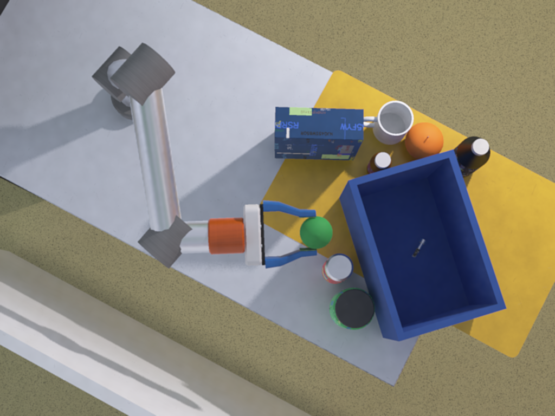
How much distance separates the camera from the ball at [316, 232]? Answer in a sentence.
Along the camera's viewing axis, the ball at [316, 232] is 1.4 m out.
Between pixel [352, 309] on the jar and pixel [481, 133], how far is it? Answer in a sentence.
Between pixel [352, 309] on the jar and pixel [481, 133], the distance is 1.3 m.
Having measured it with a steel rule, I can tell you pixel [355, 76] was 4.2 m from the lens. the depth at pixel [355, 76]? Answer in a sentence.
Relative to the camera, pixel [355, 76] sits at a depth of 4.2 m.
